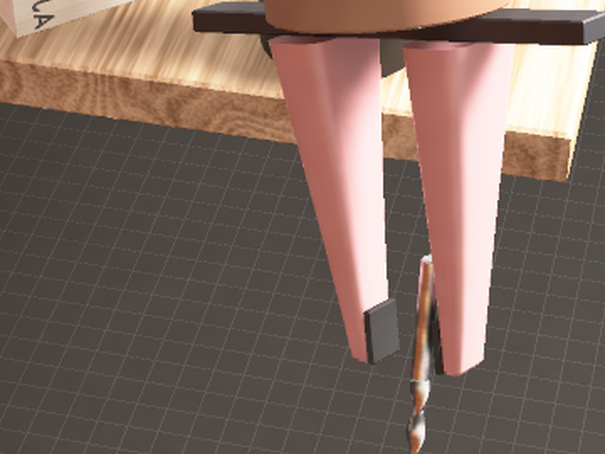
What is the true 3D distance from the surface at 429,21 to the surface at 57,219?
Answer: About 160.1 centimetres
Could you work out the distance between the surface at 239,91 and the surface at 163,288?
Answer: About 103.4 centimetres
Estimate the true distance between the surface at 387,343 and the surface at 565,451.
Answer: About 129.4 centimetres
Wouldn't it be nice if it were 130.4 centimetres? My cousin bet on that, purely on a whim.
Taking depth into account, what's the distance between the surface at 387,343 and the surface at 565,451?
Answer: About 129.4 centimetres
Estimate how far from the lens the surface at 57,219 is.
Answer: About 203.8 centimetres
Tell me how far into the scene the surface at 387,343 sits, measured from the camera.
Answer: About 52.2 centimetres
